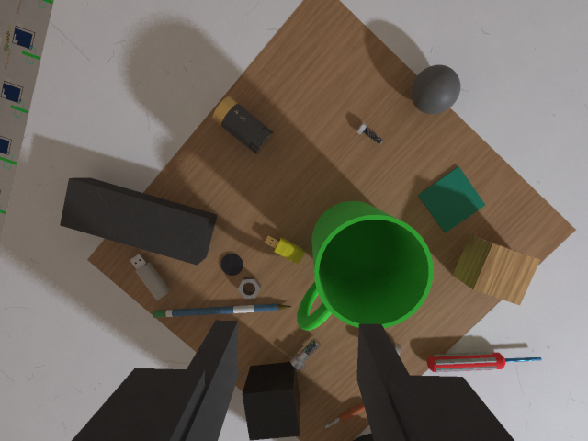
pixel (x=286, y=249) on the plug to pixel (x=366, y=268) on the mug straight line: 8 centimeters.
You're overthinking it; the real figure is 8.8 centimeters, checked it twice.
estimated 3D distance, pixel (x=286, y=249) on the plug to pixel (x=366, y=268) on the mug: 8.8 centimeters.
